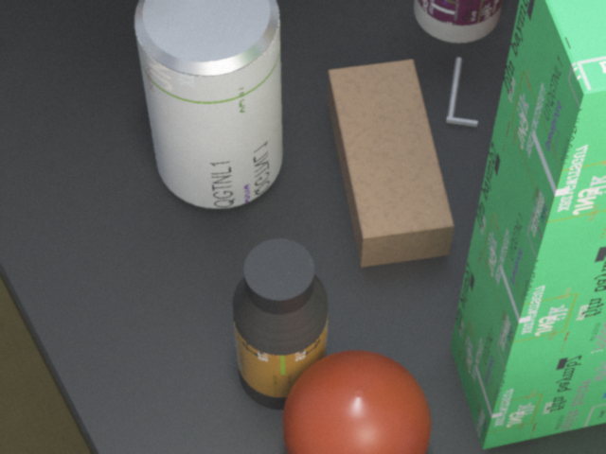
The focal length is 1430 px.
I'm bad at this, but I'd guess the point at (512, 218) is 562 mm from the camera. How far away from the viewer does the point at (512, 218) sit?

around 535 mm

